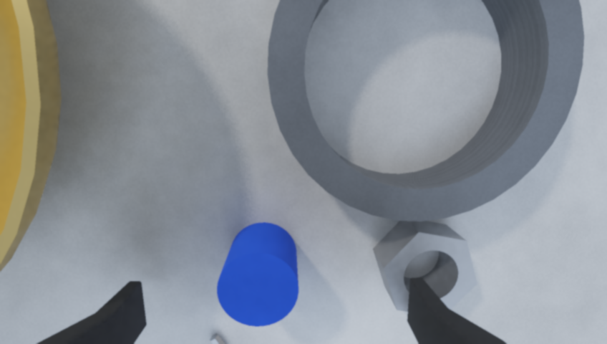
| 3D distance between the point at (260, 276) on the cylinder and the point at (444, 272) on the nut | 3 inches |
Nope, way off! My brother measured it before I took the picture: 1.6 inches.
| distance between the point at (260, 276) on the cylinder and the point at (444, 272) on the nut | 1.6 inches |
